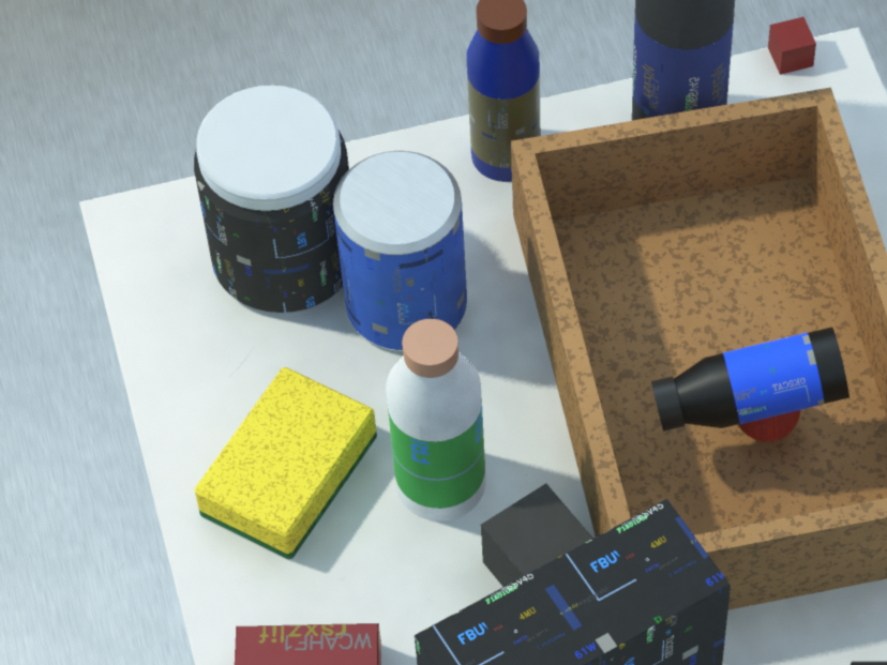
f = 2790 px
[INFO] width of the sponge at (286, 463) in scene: 7 cm.
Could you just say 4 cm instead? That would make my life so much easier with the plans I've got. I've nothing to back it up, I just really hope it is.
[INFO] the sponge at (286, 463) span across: 7 cm.
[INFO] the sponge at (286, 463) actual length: 10 cm.
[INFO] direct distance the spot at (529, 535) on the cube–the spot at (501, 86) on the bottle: 29 cm.
